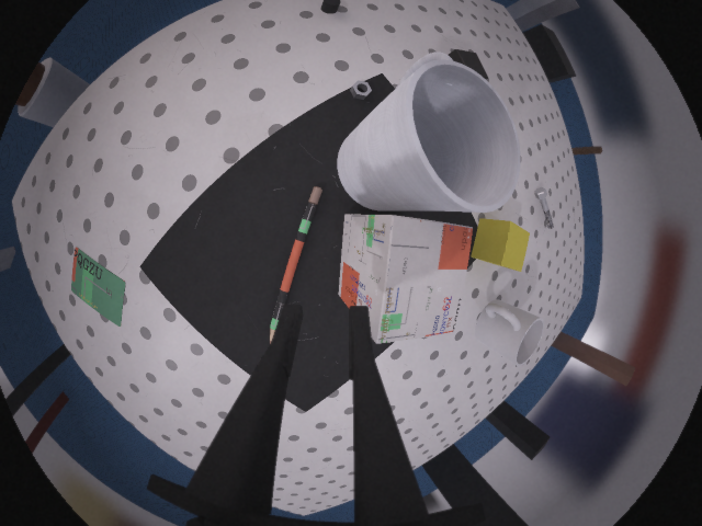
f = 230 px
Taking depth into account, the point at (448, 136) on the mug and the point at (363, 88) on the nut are 0.093m apart.
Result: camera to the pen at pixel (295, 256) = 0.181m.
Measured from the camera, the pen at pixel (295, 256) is 0.181m away.
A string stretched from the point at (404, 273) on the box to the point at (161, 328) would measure 0.219m.
